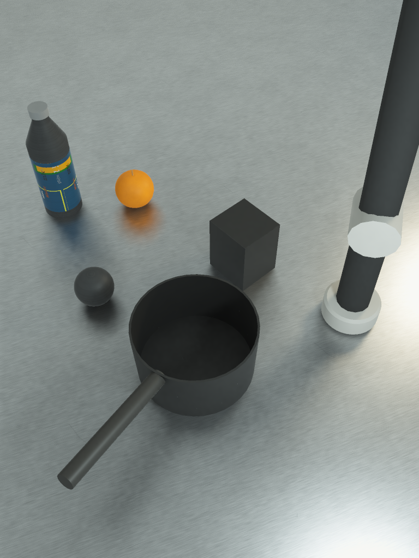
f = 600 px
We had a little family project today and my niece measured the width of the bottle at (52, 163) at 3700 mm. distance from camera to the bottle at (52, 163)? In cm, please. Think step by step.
3700 mm can't be right, so I'll go by the picture.
True size ≈ 6.2 cm
Edges: (32, 165), (70, 153)
Size in the image = sqrt((70 - 32)^2 + (165 - 153)^2) = 40 px
Distance = focal length * true size / size in the image = 600 * 6.2 / 40 = 93.0 cm
